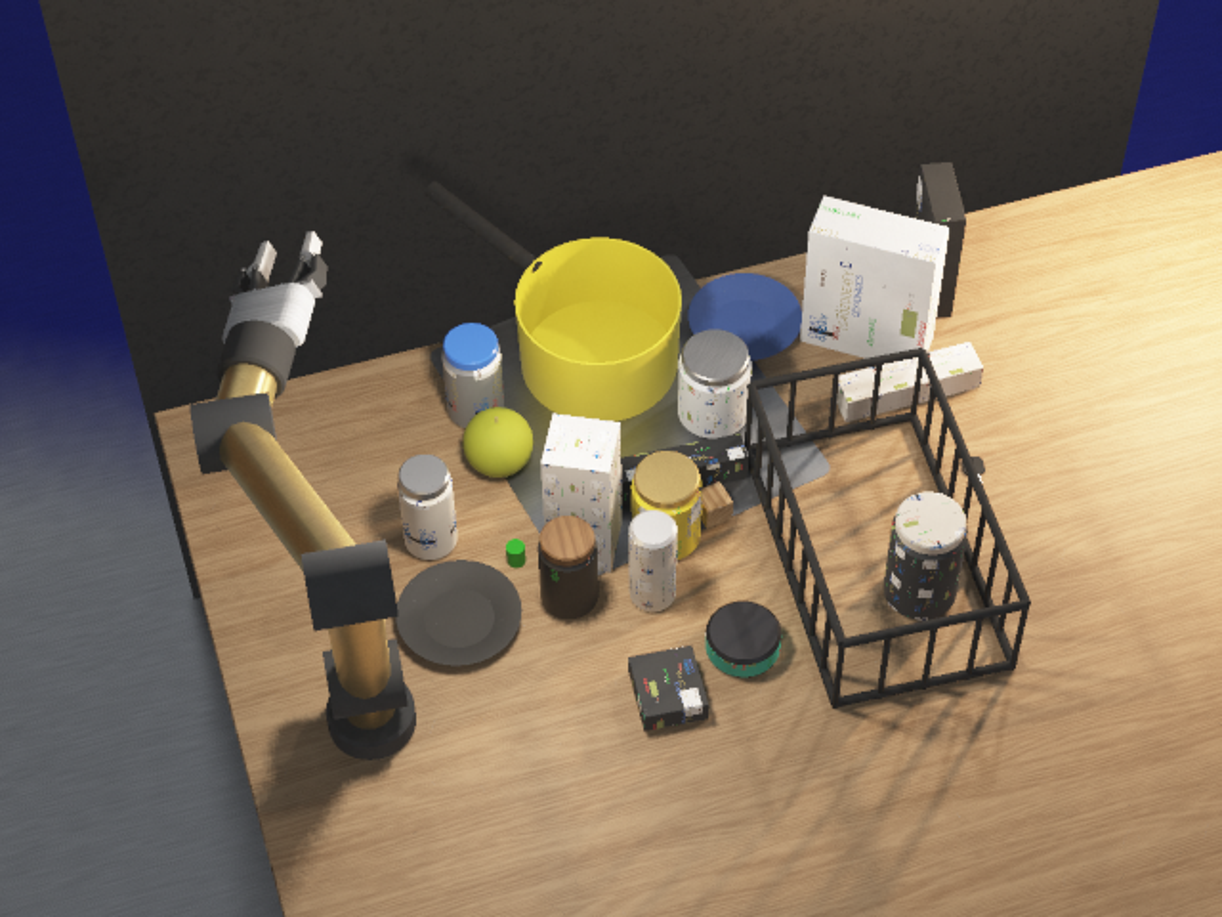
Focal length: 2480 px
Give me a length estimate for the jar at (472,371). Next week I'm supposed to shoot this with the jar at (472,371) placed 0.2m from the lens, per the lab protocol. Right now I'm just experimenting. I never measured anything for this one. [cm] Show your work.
Depth ≈ 294.2 cm
Opposite edges: (468, 323), (477, 412)
Apparent size = √((477 − 468)² + (412 − 323)²) = 89 px
Real size = depth × apparent size / focal length = 294.2 × 89 / 2480 = 10.6 cm
